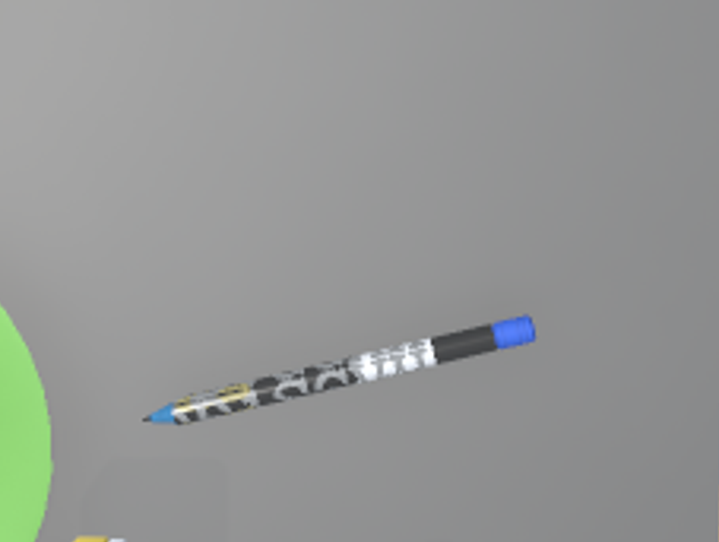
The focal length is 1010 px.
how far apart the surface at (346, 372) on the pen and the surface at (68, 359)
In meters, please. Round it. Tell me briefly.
0.09 meters
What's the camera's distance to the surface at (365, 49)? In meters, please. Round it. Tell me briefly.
It's 0.31 meters away.
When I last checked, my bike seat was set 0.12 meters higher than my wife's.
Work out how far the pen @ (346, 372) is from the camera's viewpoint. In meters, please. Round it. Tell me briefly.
The camera is 0.32 meters from the pen @ (346, 372).
